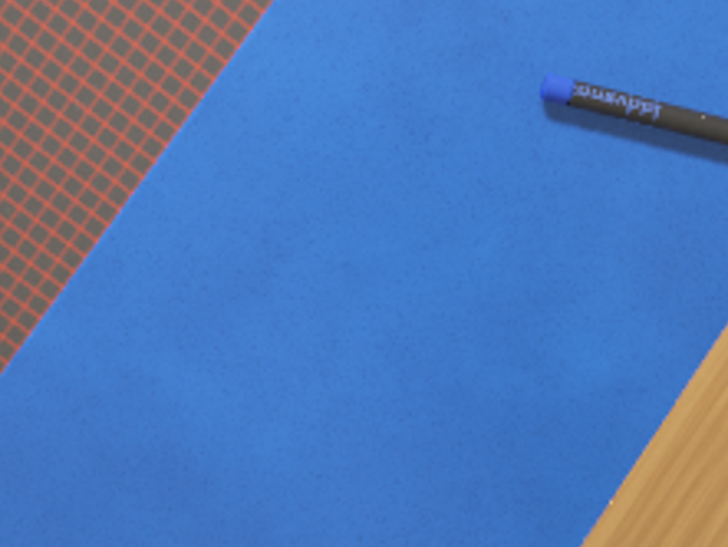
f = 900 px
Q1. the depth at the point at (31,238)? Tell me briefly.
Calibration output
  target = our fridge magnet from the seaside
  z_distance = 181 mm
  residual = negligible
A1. Roughly 1293 mm from the viewpoint.

